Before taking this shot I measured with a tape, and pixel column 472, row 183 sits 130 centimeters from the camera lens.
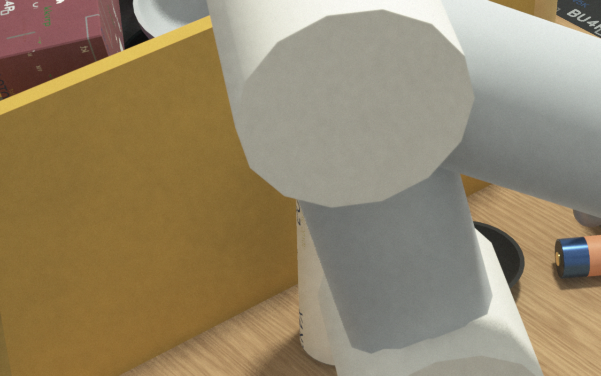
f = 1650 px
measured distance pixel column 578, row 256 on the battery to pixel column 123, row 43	36.5 centimeters
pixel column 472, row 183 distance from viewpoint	130 centimeters
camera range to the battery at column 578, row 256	120.9 centimeters
